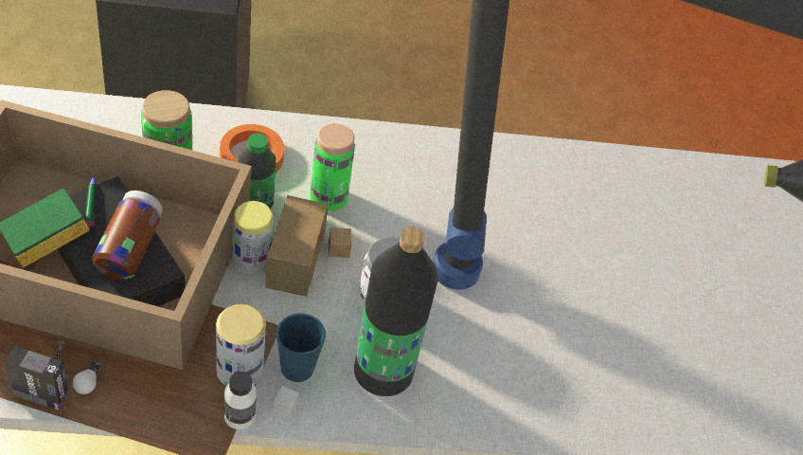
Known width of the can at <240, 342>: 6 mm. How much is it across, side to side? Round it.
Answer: I think there's been a mix-up: it looks like 6 centimeters, not 6 mm.
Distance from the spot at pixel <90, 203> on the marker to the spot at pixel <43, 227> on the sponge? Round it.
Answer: about 9 centimeters
